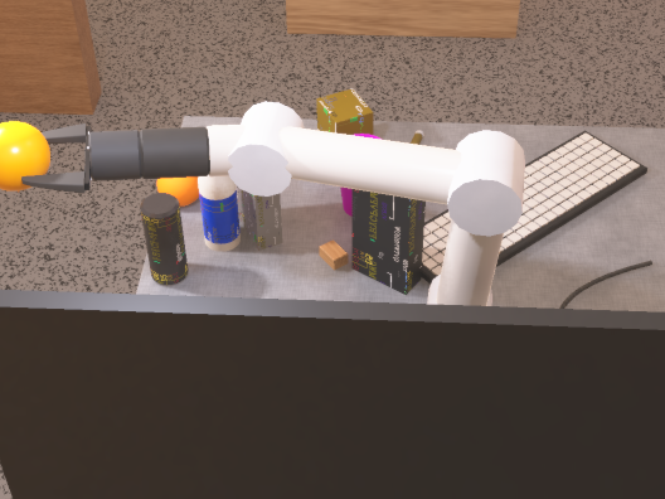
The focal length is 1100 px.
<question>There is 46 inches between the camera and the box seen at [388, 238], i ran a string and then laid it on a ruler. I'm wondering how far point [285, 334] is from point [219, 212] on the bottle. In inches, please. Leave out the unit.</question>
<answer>20.9</answer>
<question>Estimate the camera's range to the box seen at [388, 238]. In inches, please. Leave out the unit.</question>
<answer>46</answer>
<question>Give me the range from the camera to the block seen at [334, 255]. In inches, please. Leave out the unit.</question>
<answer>48.5</answer>
